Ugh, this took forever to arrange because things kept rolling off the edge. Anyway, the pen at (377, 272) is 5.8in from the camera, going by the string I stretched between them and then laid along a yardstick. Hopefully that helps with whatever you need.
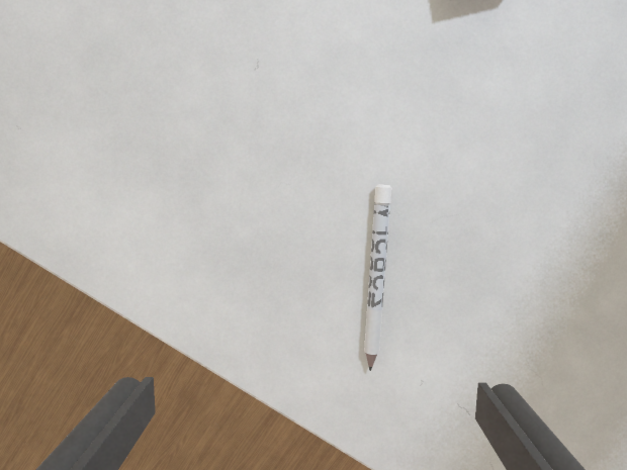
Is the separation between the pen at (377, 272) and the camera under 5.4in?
no
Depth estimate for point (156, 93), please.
approximately 5.6in
